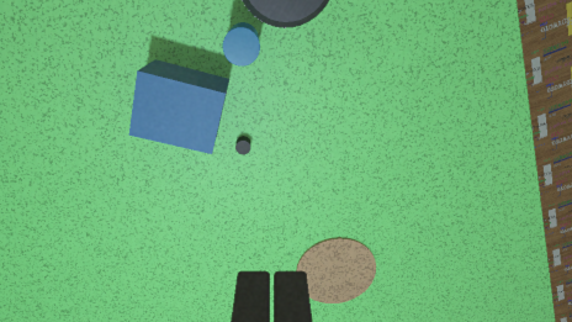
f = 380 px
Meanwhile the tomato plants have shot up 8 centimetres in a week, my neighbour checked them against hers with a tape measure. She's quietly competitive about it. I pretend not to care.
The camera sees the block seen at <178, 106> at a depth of 32.7 centimetres.
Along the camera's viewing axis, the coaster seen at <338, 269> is 48.6 centimetres out.
